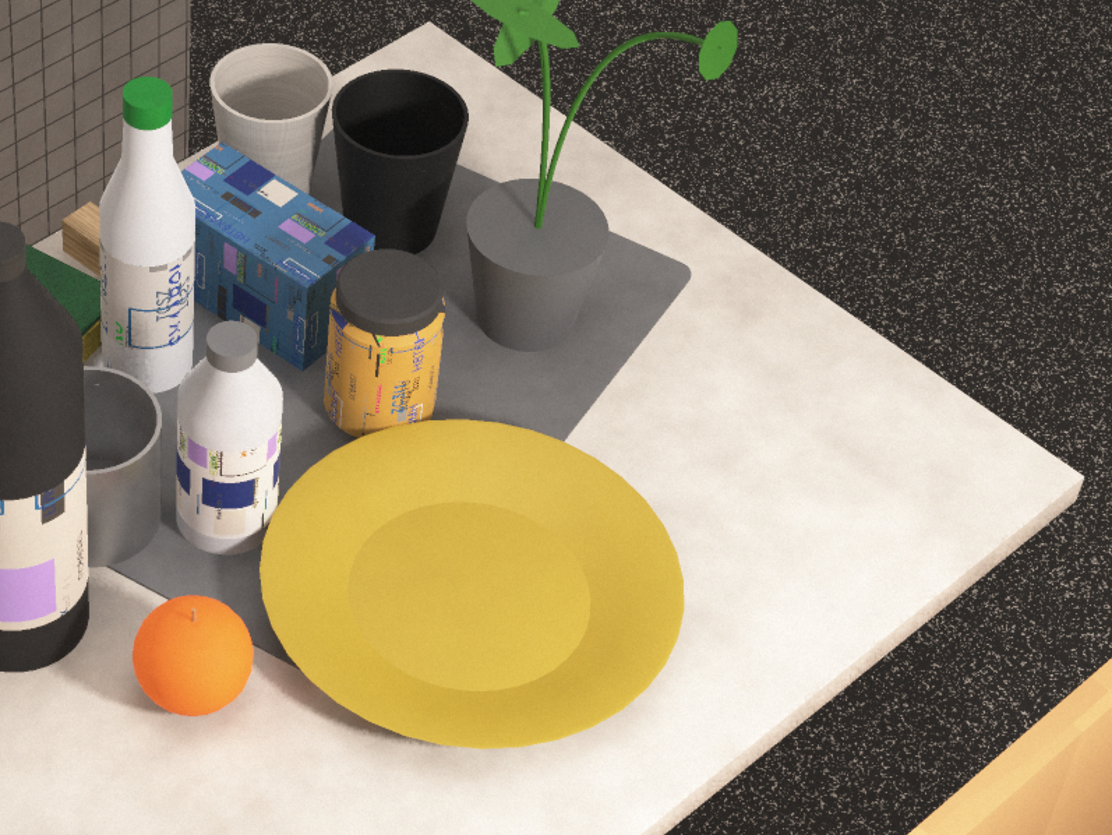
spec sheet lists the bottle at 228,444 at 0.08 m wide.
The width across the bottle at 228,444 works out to 0.08 m.
